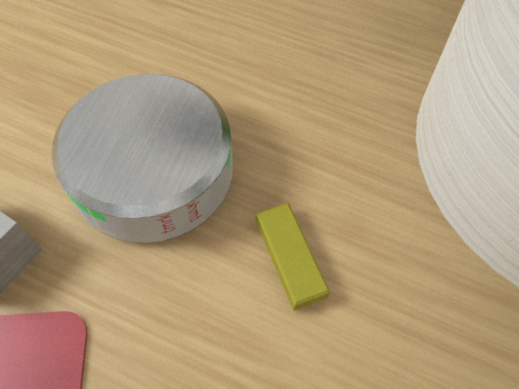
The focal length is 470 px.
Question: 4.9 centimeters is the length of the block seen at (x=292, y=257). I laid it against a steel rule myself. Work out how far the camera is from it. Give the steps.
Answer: True size = 4.9 cm (as stated)
Edge pixels: (273, 208), (312, 303)
Size in pixels = sqrt((312 - 273)^2 + (303 - 208)^2) = 103 px
Depth = focal length * true size / size in pixels = 470 * 4.9 / 103 = 22.4 cm
